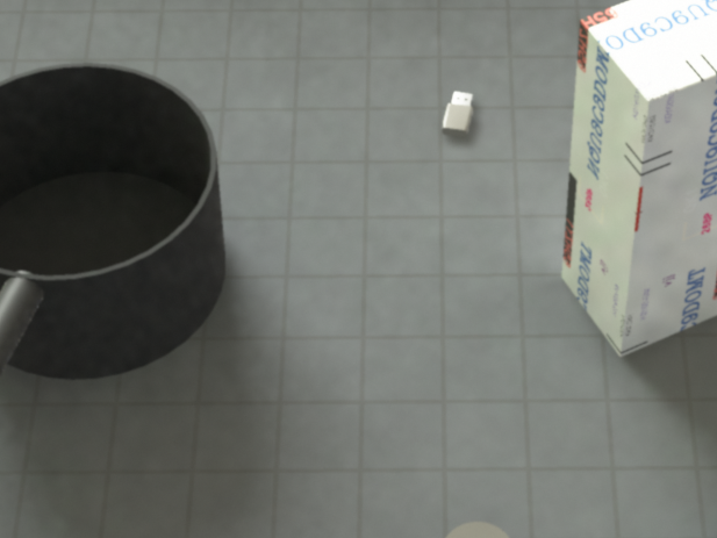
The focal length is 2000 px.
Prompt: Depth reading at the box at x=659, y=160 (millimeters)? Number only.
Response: 1054

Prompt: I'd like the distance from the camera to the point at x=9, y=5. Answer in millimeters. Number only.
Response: 1390

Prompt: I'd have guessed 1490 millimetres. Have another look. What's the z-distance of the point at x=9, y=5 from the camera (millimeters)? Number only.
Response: 1390

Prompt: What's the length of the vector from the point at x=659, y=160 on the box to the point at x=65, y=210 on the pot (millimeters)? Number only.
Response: 400

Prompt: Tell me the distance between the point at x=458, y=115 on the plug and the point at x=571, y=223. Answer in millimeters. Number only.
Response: 159

